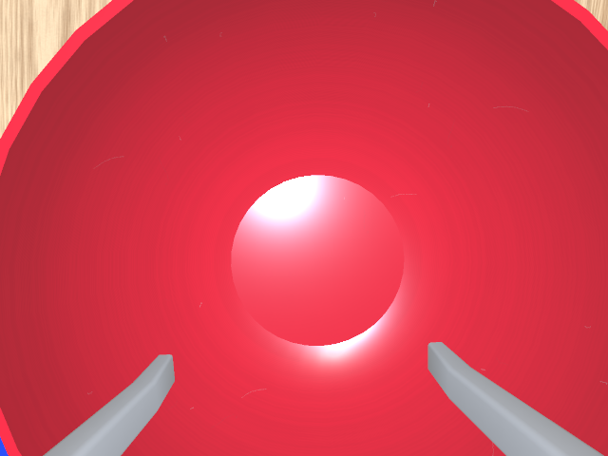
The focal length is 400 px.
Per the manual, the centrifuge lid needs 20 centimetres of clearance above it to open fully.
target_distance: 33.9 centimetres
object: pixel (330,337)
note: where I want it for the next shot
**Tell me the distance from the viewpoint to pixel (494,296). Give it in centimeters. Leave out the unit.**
16

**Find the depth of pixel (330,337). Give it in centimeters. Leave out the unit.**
18

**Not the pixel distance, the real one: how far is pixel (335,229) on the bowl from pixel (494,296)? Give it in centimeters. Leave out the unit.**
6.8

